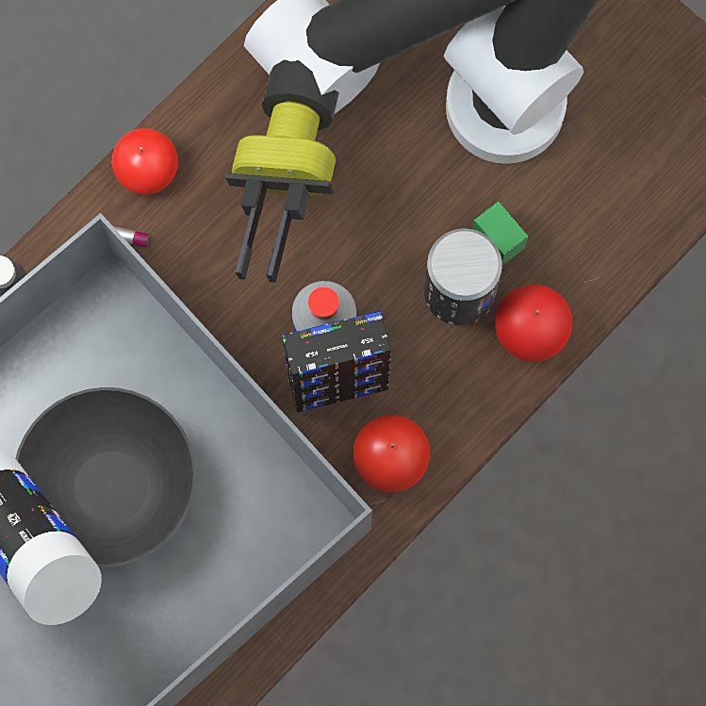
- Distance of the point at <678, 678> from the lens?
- 2.92 m
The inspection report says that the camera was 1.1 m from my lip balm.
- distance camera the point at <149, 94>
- 3.11 m
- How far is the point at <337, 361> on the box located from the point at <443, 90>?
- 0.39 m
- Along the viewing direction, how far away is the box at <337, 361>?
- 2.05 m
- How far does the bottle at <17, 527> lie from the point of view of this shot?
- 1.98 m
